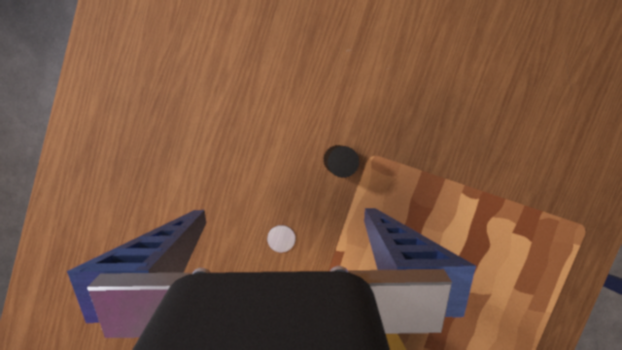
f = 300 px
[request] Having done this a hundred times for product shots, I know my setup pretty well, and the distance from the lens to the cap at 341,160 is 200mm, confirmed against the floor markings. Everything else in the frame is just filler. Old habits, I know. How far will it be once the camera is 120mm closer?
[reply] 80mm
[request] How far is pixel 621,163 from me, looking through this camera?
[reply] Approx. 244mm
